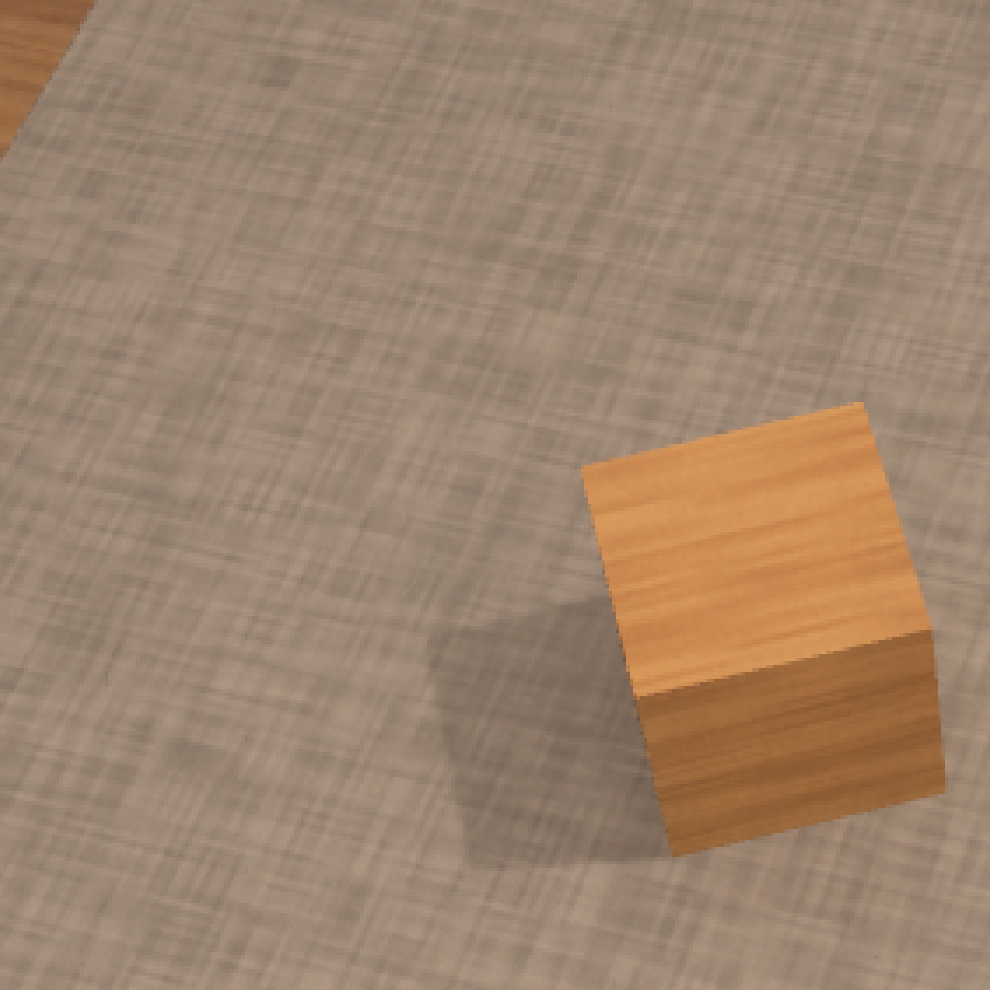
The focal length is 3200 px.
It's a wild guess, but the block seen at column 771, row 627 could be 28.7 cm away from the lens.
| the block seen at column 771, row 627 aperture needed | 5.8 cm |
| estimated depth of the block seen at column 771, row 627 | 62.1 cm |
